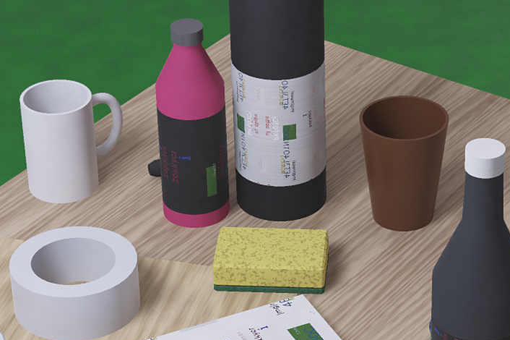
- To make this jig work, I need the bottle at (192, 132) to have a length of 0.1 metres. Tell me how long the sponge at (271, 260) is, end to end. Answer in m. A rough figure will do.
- 0.1 metres
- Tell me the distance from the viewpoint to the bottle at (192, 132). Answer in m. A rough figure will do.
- 2 metres
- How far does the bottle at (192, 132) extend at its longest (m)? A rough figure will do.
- 0.2 metres
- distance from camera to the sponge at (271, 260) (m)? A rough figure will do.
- 2 metres
